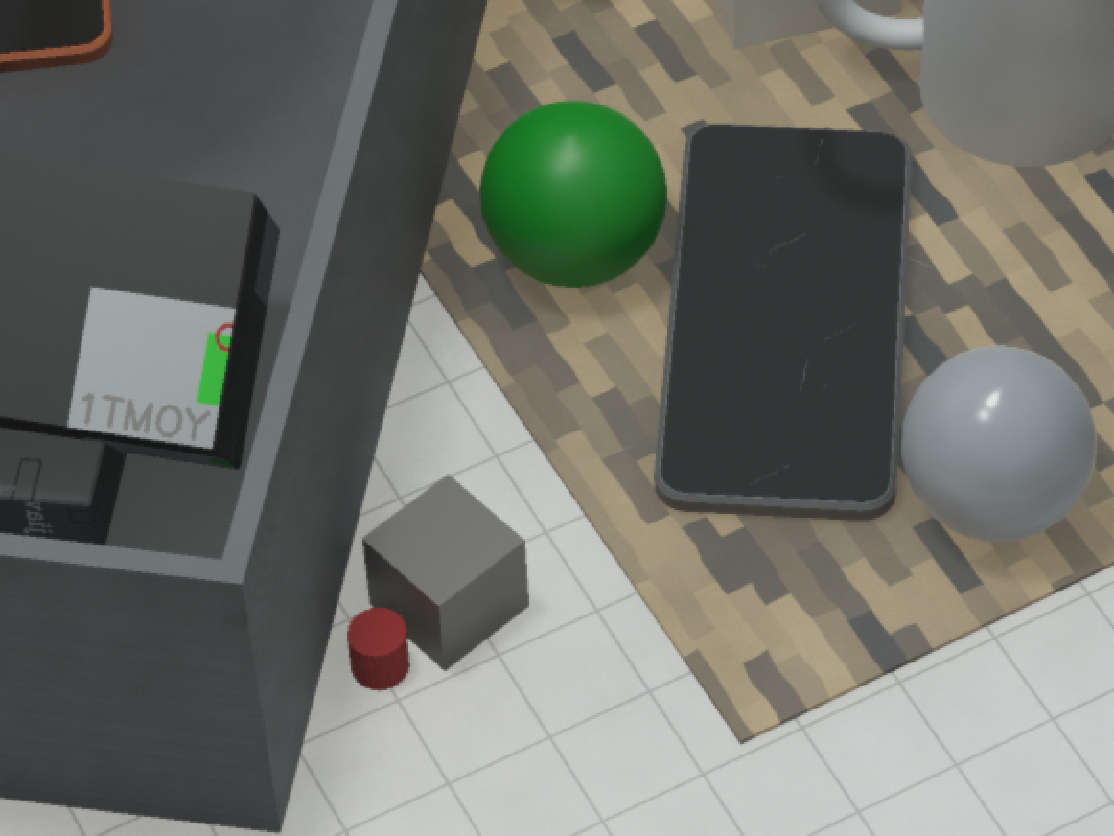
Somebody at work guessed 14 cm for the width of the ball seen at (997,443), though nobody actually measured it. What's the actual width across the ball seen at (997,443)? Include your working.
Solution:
Depth ≈ 120.5 cm
Edge pixels: (902, 444), (1095, 444)
Apparent size = 1095 − 902 = 193 px
Focal length ≈ 4210 px
Physical size = depth × apparent size / focal length = 120.5 × 193 / 4210 = 5.5 cm
